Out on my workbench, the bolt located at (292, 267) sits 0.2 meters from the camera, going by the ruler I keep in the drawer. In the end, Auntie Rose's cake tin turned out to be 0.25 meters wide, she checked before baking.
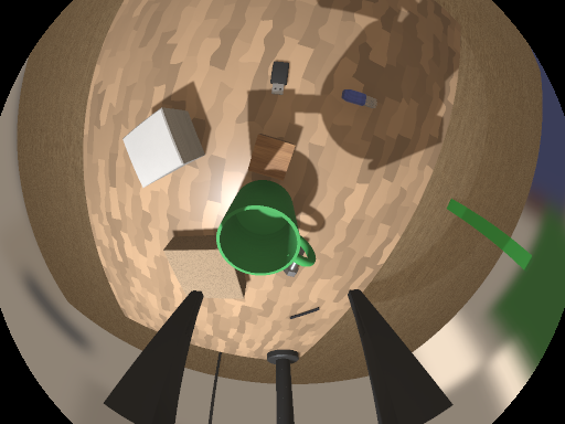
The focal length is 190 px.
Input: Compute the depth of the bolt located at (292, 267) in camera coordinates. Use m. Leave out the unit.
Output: 0.2
